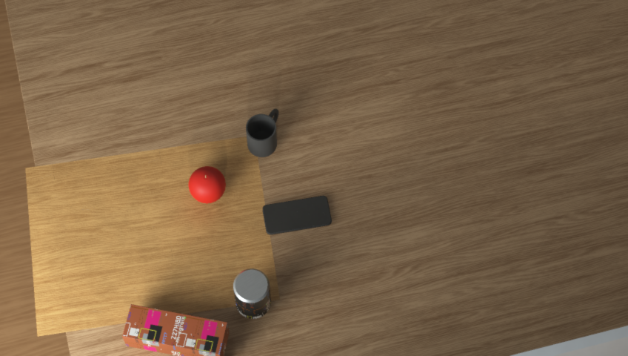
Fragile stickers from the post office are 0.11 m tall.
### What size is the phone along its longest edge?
Roughly 0.14 m.

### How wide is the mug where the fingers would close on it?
Close to 0.07 m.

